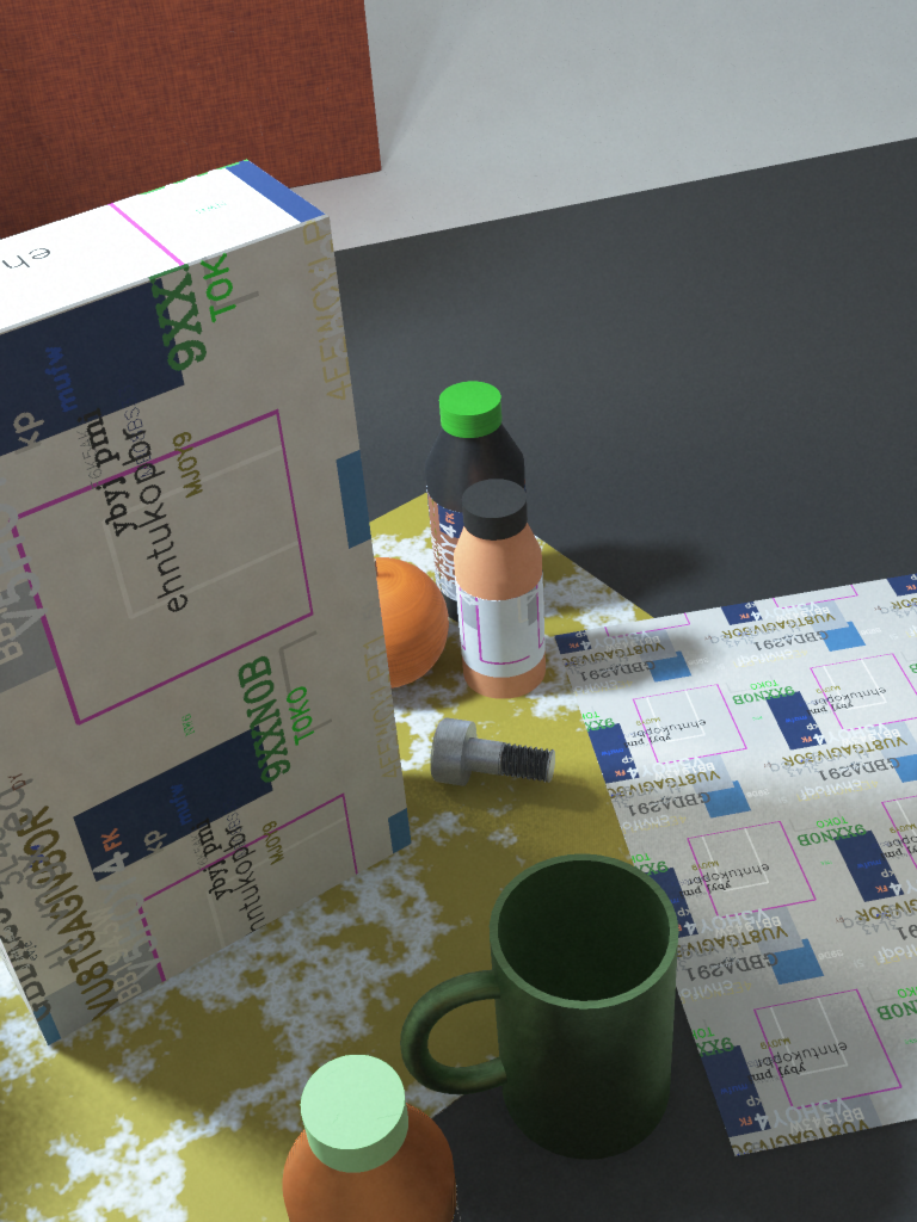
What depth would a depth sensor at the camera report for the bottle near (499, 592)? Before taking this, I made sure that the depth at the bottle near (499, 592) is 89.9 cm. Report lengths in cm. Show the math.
Distance ≈ 89.9 cm (as stated)
Answer: 89.9 cm
